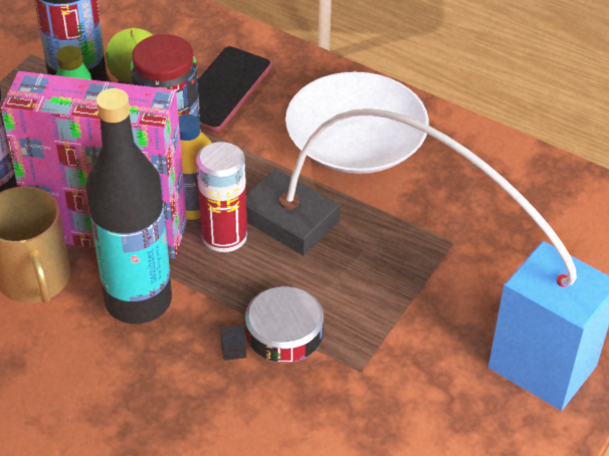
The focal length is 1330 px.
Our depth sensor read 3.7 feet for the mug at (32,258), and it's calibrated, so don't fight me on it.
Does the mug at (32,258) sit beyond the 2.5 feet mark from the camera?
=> Yes.
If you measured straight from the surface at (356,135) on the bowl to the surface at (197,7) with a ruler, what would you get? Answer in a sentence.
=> It comes to 0.9 feet.
